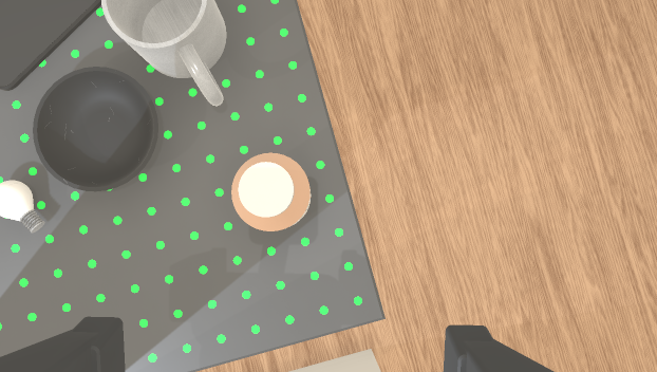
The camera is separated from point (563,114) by 133 cm.
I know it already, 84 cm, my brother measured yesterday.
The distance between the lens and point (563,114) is 84 cm.
